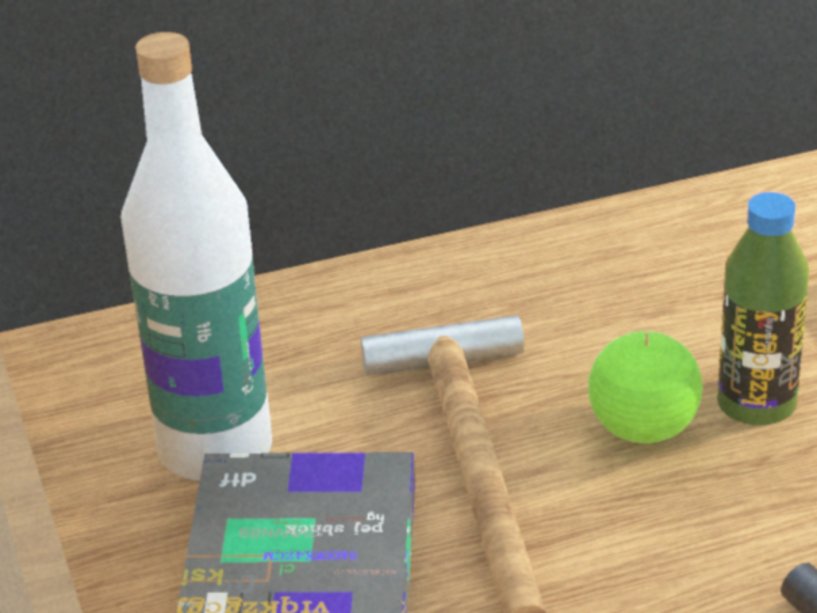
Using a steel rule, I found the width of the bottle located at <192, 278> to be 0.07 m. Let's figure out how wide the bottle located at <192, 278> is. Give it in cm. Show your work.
True size: about 7.0 cm, as given
So the width is 7.0 cm.
